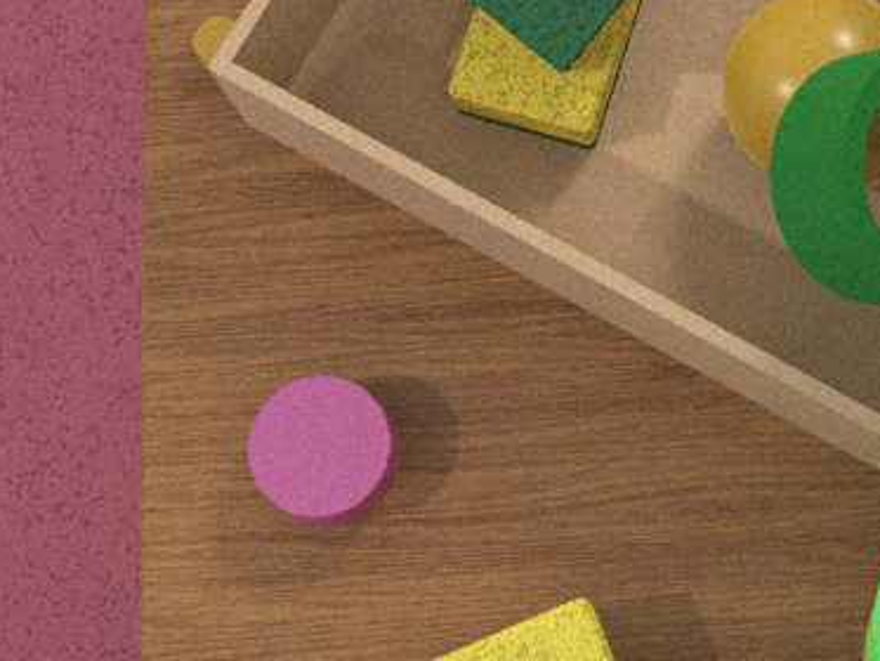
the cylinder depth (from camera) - 95.5 centimeters.
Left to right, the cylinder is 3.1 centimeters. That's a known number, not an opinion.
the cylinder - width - 3.1 centimeters.
